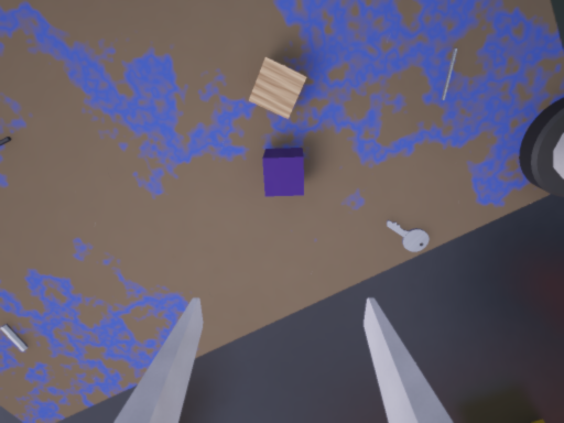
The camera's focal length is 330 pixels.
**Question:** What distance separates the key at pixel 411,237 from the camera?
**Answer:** Around 13.4 in.

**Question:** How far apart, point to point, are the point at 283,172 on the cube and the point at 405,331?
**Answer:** Around 48.5 in.

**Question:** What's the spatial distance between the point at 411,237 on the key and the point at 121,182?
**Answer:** Around 11.6 in.

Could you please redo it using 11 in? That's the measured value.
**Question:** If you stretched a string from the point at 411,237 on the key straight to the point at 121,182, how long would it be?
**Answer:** 11 in.

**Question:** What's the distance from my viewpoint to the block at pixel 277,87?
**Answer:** Around 9.6 in.

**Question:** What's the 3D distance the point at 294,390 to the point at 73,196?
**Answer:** Around 52 in.

